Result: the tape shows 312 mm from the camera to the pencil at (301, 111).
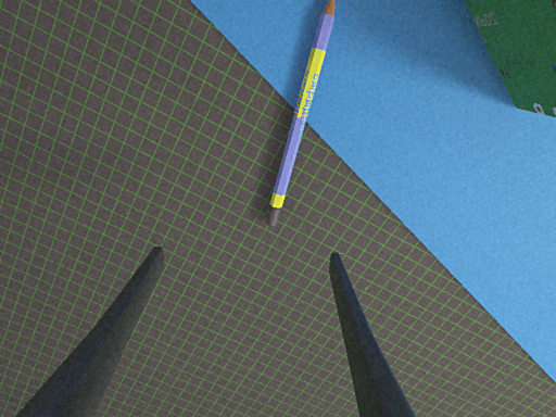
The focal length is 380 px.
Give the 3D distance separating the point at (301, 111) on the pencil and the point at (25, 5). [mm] 229 mm
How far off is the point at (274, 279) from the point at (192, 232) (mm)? 94 mm
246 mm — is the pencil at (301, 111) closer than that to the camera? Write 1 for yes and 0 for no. 0
